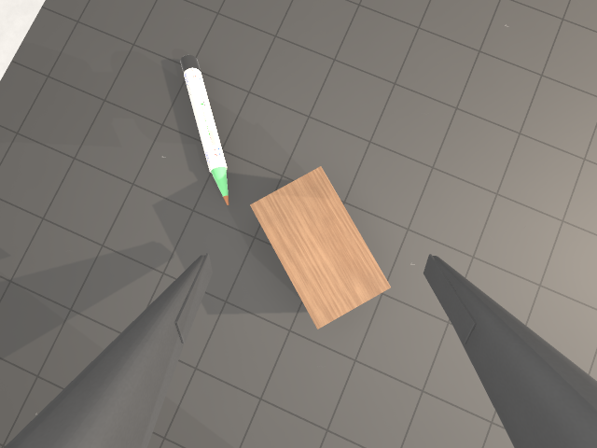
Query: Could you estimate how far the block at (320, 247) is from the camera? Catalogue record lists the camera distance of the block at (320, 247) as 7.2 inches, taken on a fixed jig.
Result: You said it's 7.2 inches.
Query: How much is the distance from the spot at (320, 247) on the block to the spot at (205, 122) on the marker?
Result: 5.6 inches
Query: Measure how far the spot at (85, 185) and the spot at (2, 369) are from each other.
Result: It comes to 6.4 inches.
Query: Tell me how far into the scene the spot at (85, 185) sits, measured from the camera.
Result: Depth: 9.5 inches.
